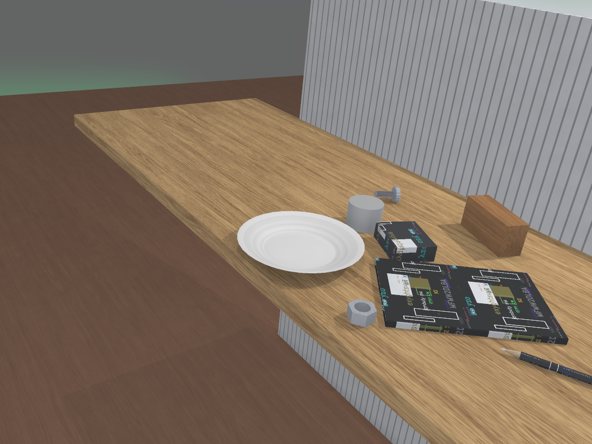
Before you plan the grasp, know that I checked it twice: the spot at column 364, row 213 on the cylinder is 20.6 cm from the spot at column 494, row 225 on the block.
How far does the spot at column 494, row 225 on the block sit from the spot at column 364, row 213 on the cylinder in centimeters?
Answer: 20.6 cm.
